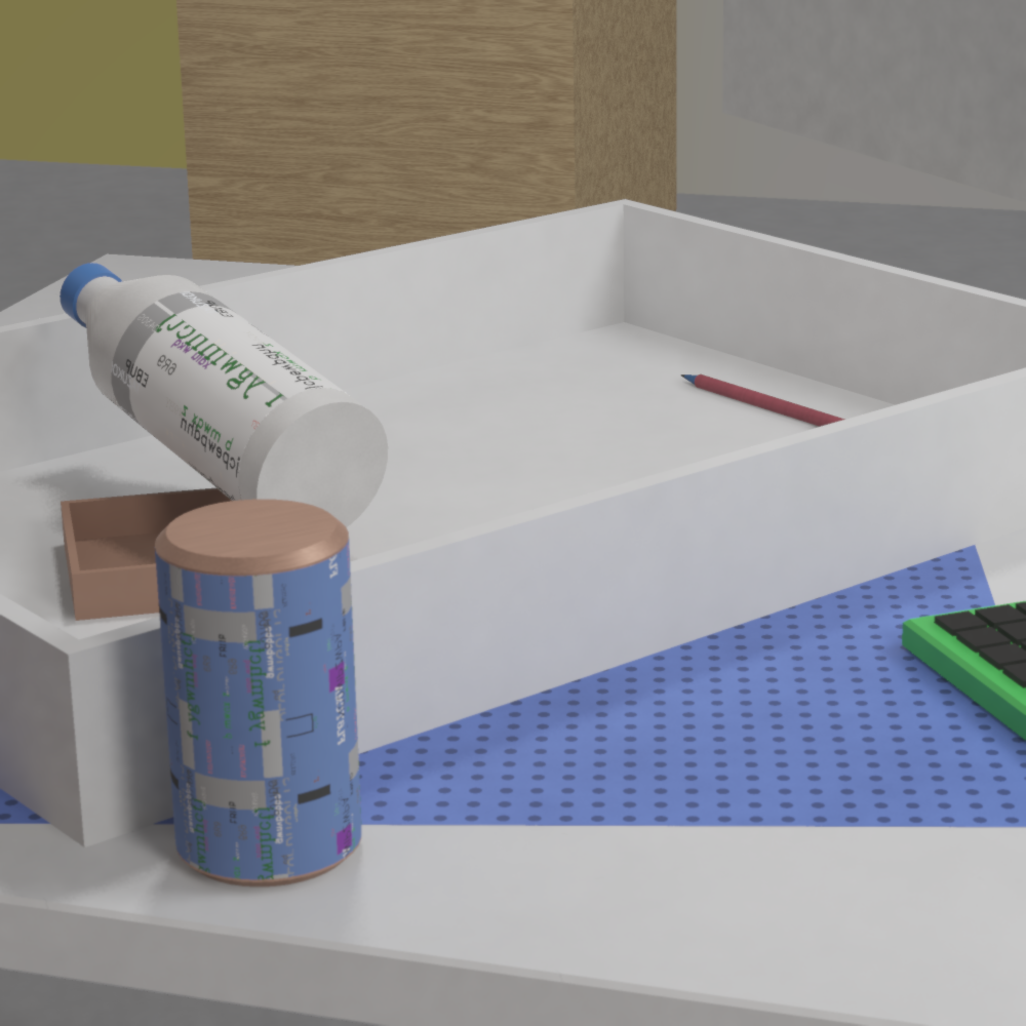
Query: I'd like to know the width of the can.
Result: My estimate is 65 mm.
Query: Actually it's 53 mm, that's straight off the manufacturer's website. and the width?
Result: 53 mm
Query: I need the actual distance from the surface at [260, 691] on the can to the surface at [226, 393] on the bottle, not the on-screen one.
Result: Straight line: 244 mm.
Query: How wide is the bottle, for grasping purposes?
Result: 54 mm
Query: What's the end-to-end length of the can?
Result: 109 mm end to end.
